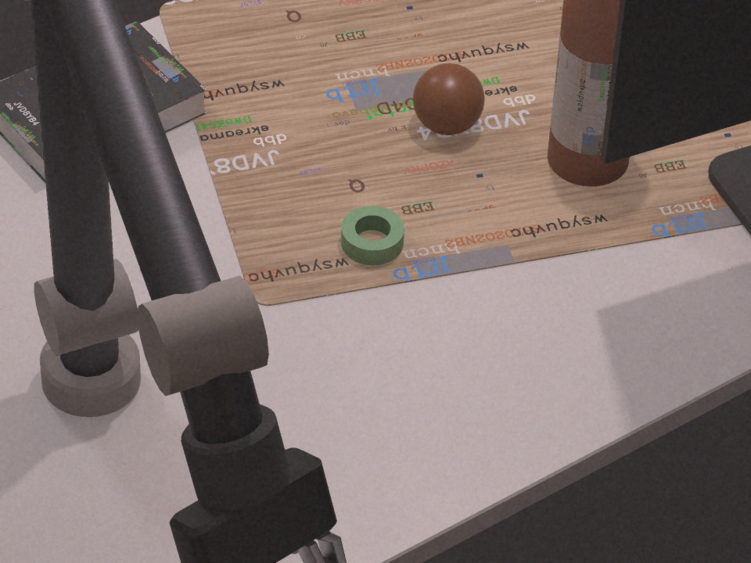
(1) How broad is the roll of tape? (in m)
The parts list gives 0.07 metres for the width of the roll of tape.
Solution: 0.07 metres
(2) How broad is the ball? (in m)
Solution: Roughly 0.08 metres
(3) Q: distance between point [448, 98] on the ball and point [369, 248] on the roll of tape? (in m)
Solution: Roughly 0.22 metres
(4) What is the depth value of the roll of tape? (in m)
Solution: Roughly 3.07 metres
